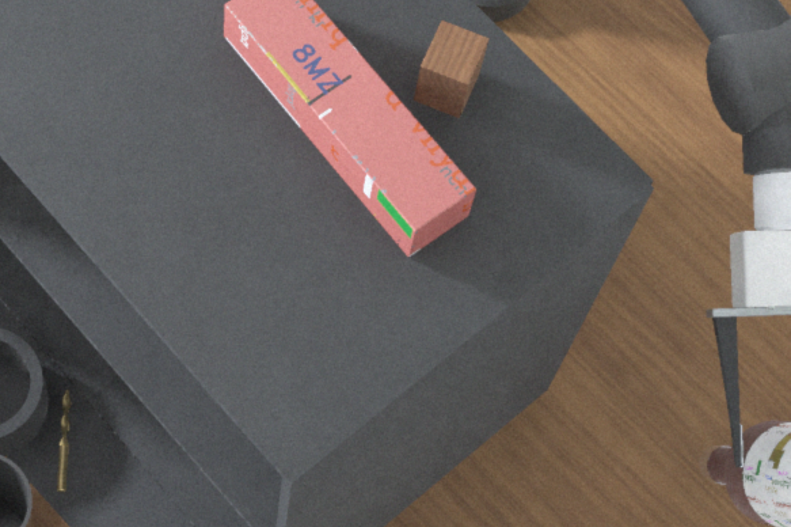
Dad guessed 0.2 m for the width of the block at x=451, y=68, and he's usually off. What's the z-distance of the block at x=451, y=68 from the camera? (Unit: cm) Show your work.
Actual size ≈ 3.3 cm
Opposite edges: (425, 59), (475, 79)
Size in the image = √((475 − 425)² + (79 − 59)²) = 54 px
Focal length ≈ 1770 px
Distance from the camera = focal length × actual size ÷ size in the image = 1770 × 3.3 ÷ 54 = 108.2 cm
